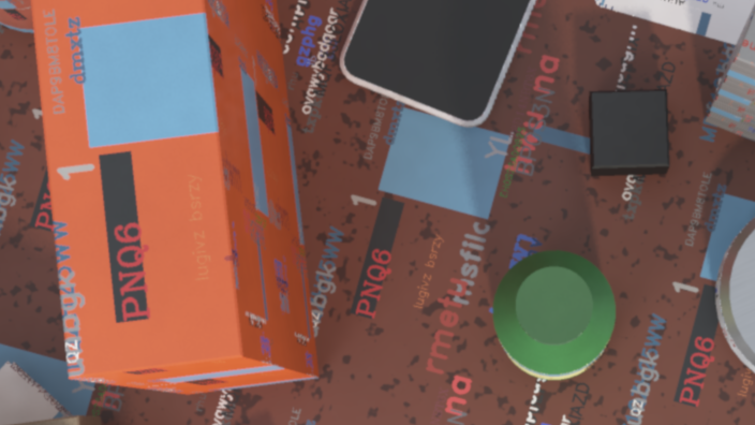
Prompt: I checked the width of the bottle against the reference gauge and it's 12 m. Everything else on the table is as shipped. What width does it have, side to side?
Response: Roughly 0.049 m. The 12 m figure must have the wrong number or unit.

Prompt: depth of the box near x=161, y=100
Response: about 0.829 m

